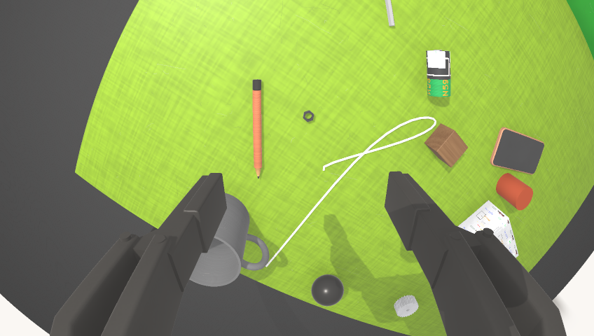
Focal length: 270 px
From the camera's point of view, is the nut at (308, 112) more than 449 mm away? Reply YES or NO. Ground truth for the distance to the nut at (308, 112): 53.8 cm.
YES
